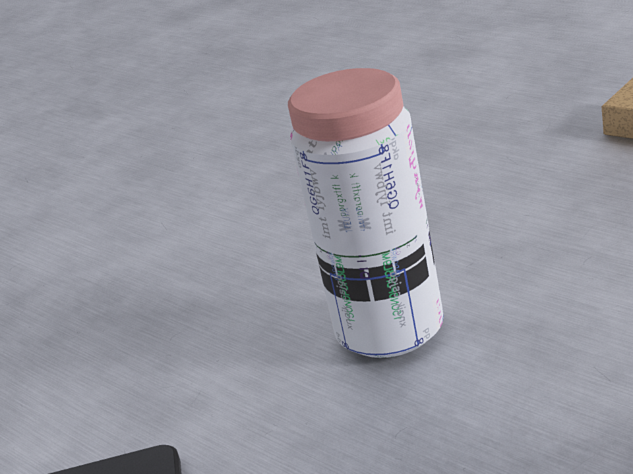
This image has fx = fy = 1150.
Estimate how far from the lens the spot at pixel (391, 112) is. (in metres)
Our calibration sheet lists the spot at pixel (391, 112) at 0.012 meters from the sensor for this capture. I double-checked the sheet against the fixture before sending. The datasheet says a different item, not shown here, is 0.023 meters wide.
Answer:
0.012 meters can't be right. It looks like about 0.559 meters.
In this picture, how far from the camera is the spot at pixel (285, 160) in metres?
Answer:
Approximately 0.858 meters.
